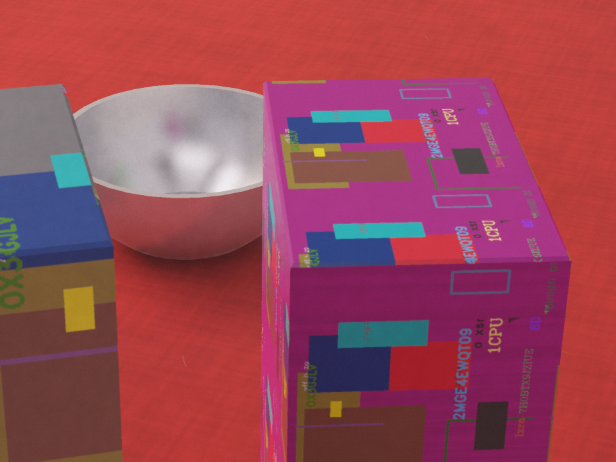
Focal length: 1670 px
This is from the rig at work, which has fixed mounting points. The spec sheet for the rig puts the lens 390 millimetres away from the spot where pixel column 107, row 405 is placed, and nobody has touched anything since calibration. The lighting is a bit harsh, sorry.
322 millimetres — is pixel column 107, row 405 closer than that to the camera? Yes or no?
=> No
